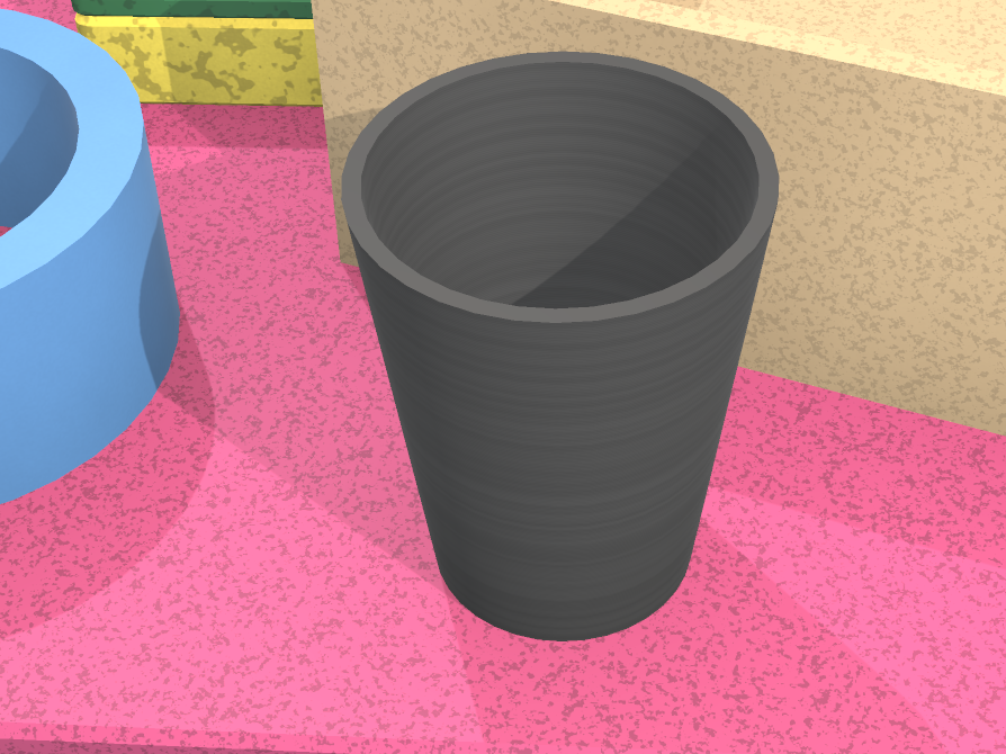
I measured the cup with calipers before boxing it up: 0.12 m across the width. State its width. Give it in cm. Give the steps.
Real size = 12.0 cm, as given
No estimate is needed, so the answer is 12.0 cm.
